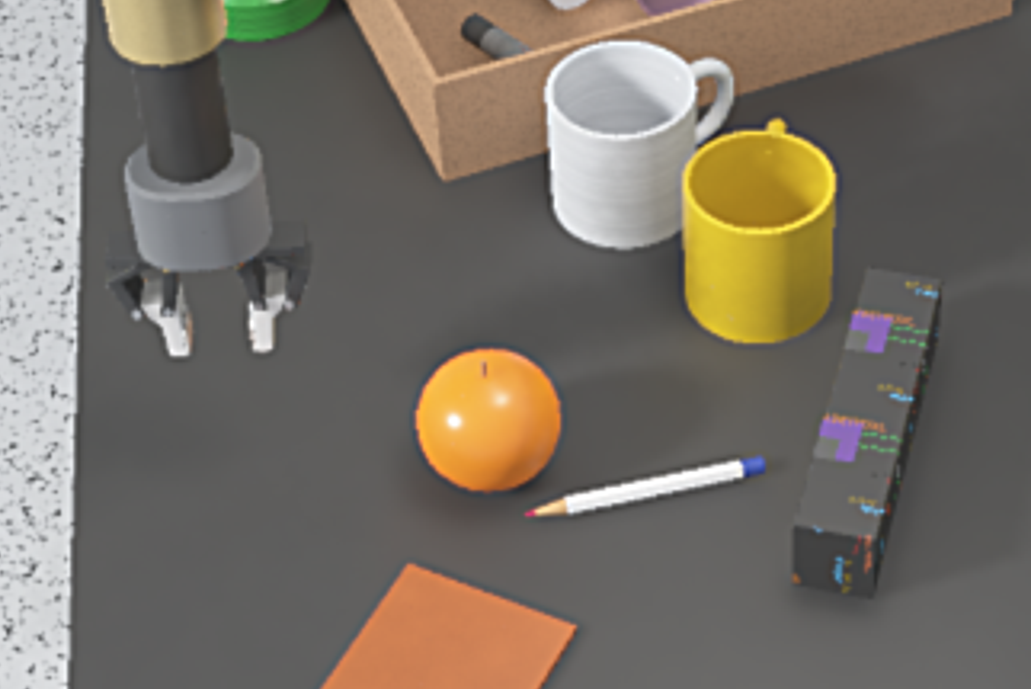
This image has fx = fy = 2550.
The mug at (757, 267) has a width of 0.08 m.
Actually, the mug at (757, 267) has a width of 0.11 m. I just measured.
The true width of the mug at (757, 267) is 0.11 m.
